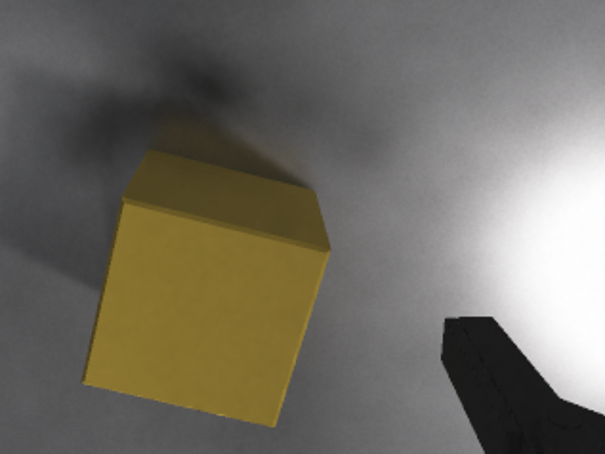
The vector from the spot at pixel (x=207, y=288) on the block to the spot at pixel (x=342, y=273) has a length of 0.061 metres.
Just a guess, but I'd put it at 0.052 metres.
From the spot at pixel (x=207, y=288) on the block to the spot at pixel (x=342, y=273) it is 0.061 metres.
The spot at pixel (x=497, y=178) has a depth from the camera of 0.214 metres.
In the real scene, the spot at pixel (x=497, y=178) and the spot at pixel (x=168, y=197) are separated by 0.094 metres, point to point.
